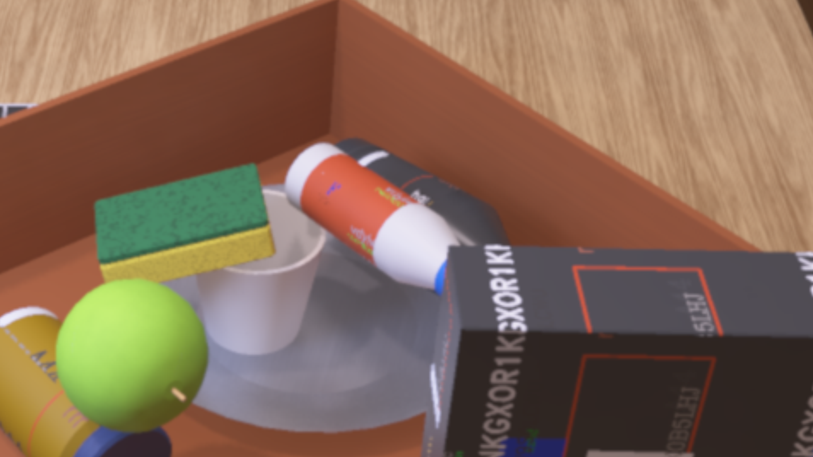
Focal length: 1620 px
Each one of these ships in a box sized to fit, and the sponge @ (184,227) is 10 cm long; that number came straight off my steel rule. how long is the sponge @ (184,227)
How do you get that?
Real size = 10.0 cm, as given
So the length is 10.0 cm.
